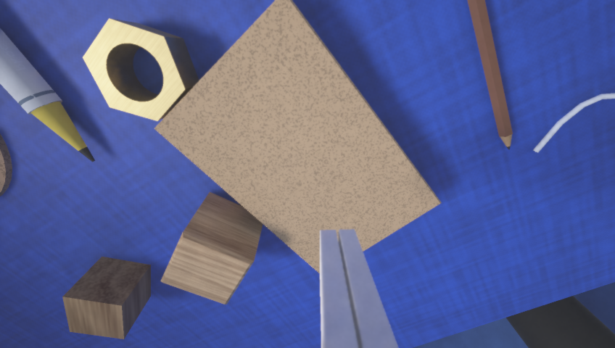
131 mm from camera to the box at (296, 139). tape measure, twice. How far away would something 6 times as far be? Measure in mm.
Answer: 786 mm
